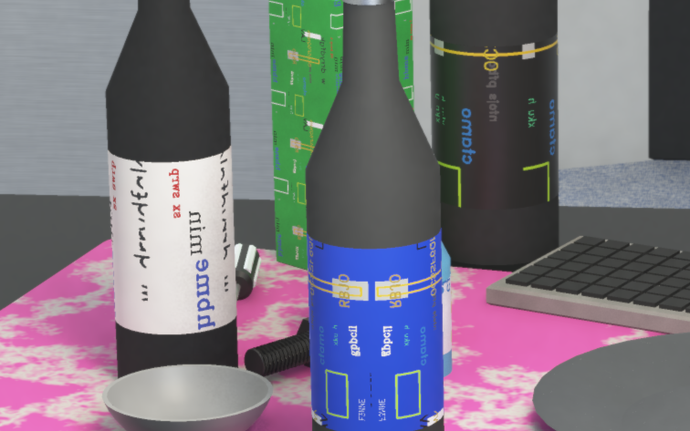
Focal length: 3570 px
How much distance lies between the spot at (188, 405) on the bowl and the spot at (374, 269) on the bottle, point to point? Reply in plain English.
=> The direct distance between the spot at (188, 405) on the bowl and the spot at (374, 269) on the bottle works out to 23 centimetres.
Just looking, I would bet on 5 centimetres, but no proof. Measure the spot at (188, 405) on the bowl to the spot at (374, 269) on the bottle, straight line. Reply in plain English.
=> The spot at (188, 405) on the bowl and the spot at (374, 269) on the bottle are 23 centimetres apart.
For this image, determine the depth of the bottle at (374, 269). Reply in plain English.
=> The bottle at (374, 269) has a depth from the camera of 199 centimetres.
